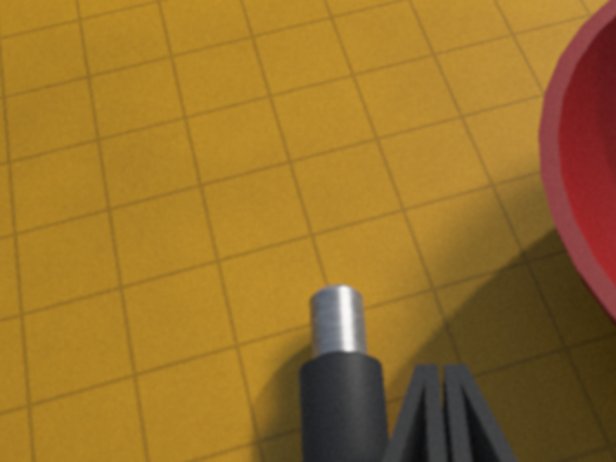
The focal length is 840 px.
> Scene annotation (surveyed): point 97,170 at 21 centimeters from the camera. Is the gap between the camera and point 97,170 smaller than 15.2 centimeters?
No.
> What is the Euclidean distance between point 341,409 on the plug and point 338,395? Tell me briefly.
Straight-line distance, point 341,409 on the plug to point 338,395: 0.3 centimeters.
